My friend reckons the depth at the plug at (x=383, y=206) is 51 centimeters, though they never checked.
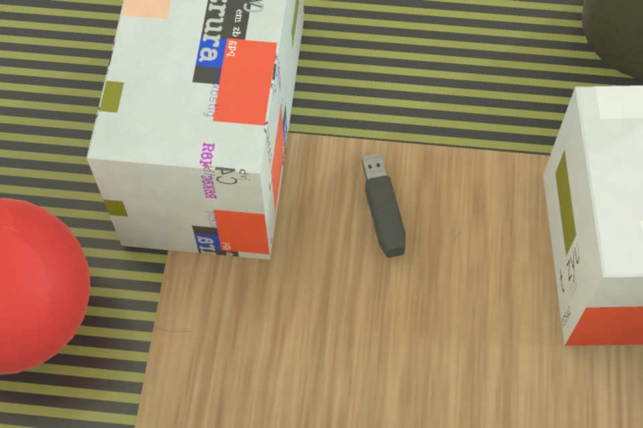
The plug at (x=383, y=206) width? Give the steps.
Depth ≈ 44.0 cm
Endpoints: (370, 208), (396, 201)
Size in pixels = √((396 − 370)² + (208 − 201)²) = 27 px
Focal length ≈ 1080 px
Physical size = depth × size in pixels / focal length = 44.0 × 27 / 1080 = 1.1 cm
